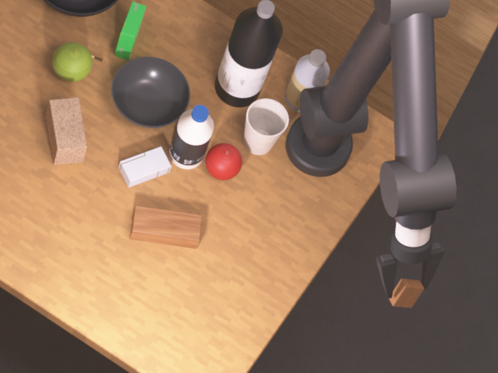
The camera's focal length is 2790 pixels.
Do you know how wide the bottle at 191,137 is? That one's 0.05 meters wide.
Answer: 0.05 meters
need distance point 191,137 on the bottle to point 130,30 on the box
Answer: approximately 0.2 meters
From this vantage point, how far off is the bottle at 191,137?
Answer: approximately 3.9 meters
